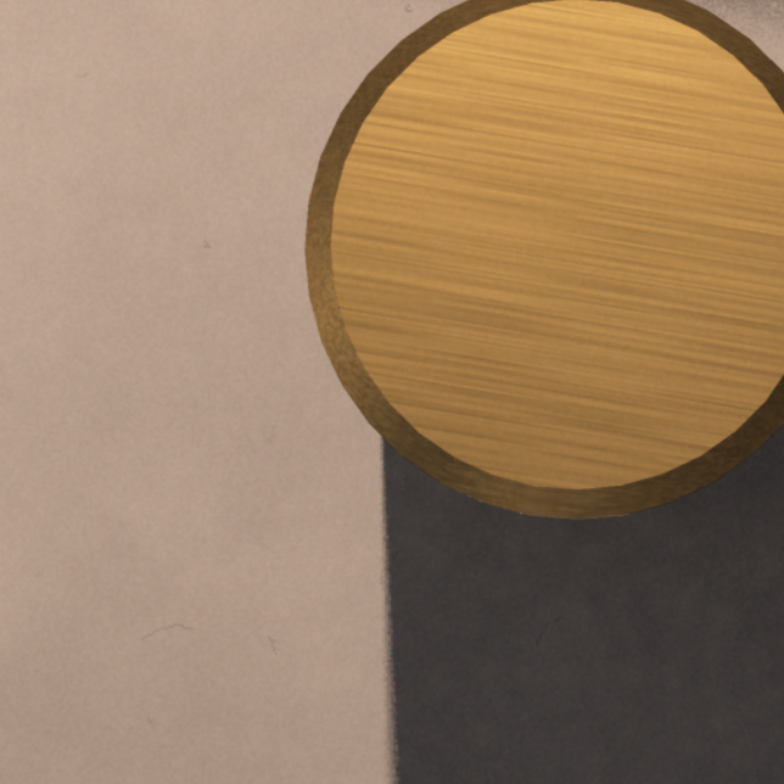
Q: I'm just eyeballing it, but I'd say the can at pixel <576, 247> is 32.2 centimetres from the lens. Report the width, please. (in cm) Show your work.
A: Distance from the camera ≈ 29.0 cm
Edges: (385, 438), (767, 56)
Apparent span = sqrt((767 - 385)^2 + (438 - 56)^2) = 540 px
Focal length ≈ 2140 px
True span = distance from the camera * apparent span / focal length = 29.0 * 540 / 2140 = 7.3 cm
